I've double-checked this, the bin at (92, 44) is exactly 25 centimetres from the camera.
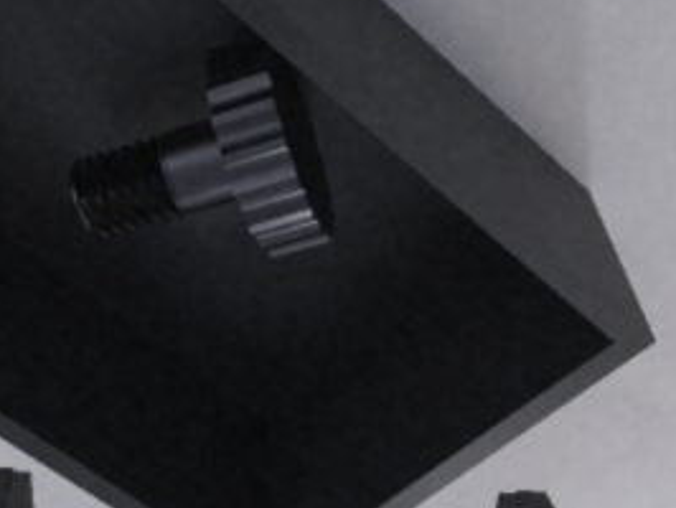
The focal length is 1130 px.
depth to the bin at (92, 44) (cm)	25
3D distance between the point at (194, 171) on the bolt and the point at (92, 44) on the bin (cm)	4.3
